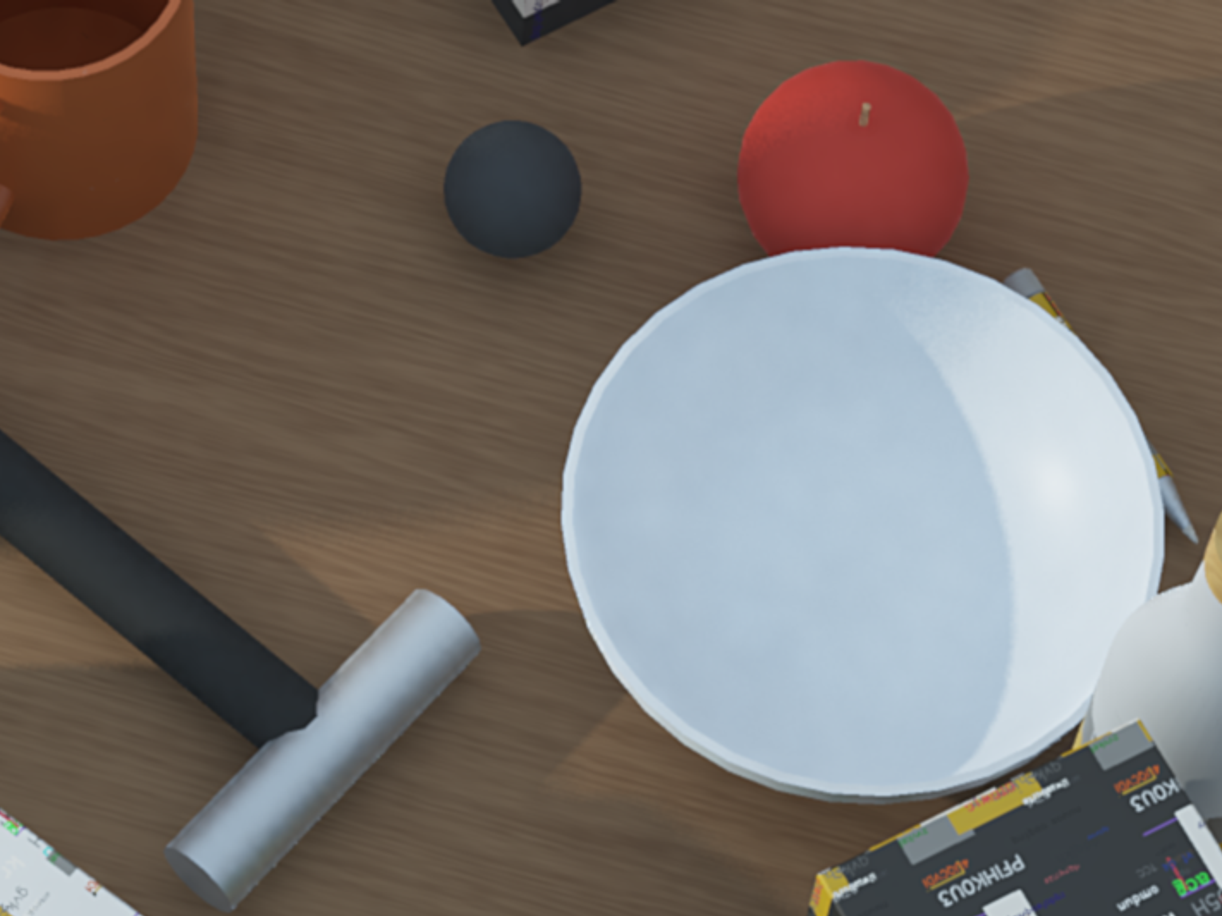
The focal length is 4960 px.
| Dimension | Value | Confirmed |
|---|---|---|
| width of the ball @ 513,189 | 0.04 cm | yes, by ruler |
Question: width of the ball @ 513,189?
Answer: I think there's been a mix-up: it looks like 0.04m, not 0.04 cm.

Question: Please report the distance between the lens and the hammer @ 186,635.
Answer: about 1.46m

